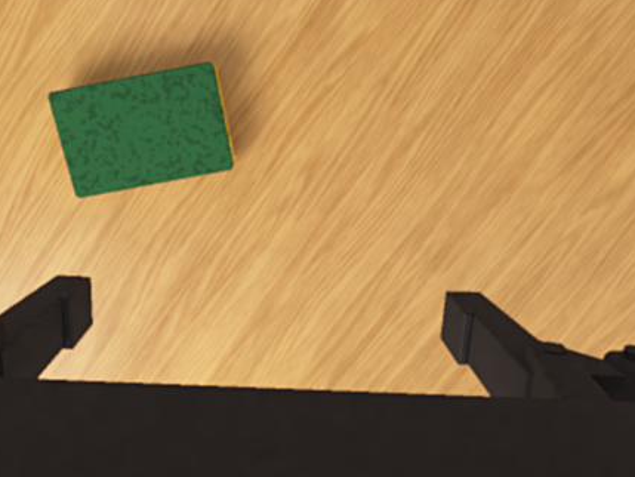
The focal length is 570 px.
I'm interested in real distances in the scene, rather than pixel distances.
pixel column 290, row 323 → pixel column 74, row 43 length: 0.235 m
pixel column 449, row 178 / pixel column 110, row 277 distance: 0.244 m
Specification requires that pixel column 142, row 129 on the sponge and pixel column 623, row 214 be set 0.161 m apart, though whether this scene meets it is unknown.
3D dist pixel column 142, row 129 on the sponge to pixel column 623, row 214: 0.331 m
